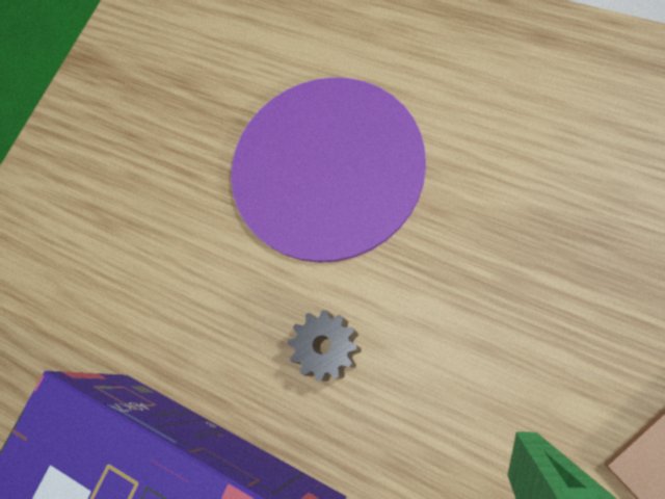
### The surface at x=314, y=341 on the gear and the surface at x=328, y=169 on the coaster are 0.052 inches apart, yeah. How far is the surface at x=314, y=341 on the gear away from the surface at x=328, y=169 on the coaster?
That 0.052 inches doesn't fit this picture. I'd estimate 2.9 inches.

